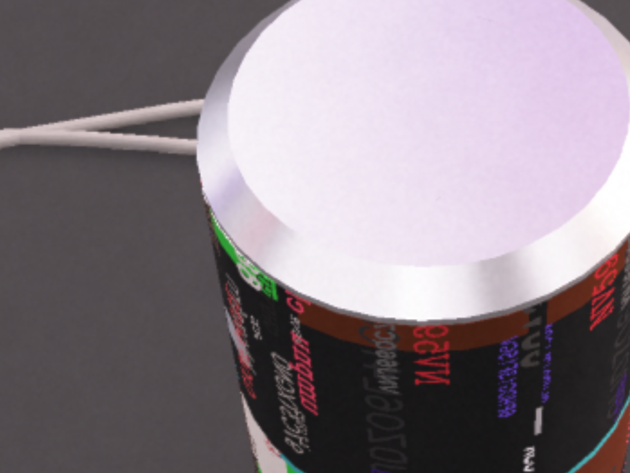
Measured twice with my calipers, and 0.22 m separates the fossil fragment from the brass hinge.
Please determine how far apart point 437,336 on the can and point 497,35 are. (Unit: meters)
0.038
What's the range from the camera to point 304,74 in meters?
0.214
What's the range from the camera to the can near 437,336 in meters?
0.2
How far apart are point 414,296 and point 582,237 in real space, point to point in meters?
0.019
